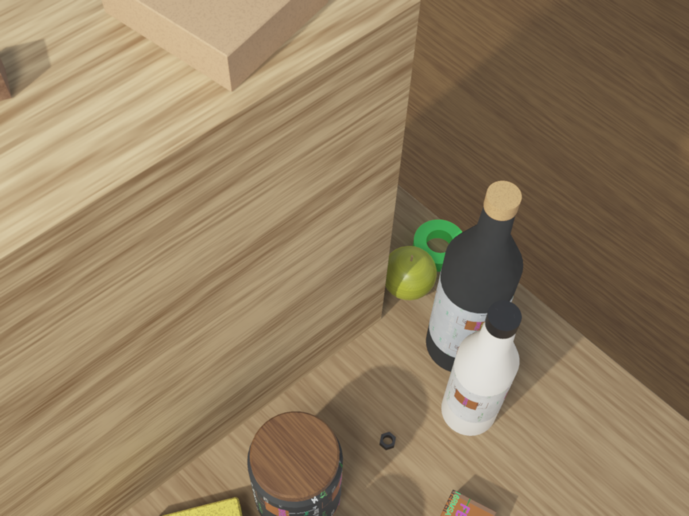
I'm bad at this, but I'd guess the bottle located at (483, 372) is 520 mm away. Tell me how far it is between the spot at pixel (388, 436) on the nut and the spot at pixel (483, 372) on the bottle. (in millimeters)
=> Just about 170 mm.
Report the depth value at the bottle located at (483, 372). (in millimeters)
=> 871 mm.
